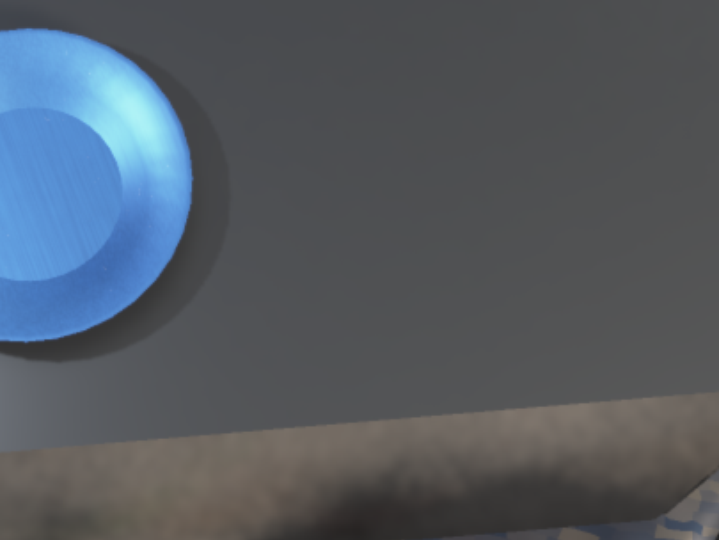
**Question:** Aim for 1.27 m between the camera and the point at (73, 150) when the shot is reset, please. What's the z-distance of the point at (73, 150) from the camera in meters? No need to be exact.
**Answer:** 1.02

